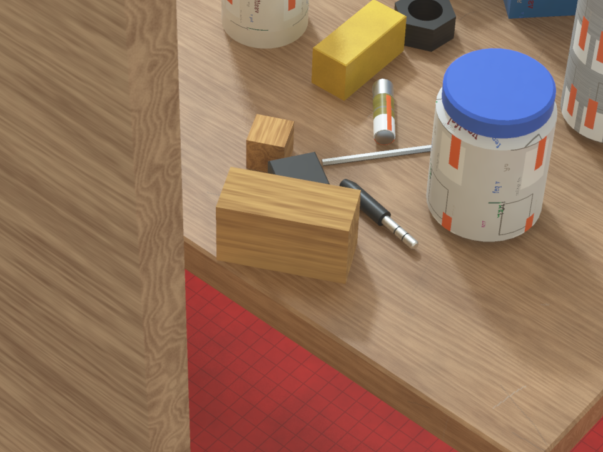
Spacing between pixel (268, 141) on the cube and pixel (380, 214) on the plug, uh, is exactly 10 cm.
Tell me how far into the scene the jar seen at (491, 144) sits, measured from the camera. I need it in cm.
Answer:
126.9 cm
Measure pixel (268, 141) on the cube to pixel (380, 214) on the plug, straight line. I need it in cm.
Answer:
10 cm
